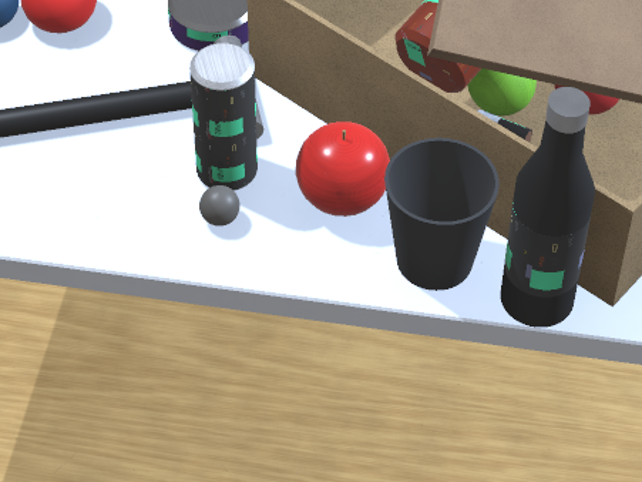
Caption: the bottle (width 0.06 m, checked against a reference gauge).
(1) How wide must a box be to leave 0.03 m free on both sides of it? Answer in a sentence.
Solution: That would be 0.12 m.
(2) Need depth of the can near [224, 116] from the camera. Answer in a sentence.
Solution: The depth is 1.42 m.
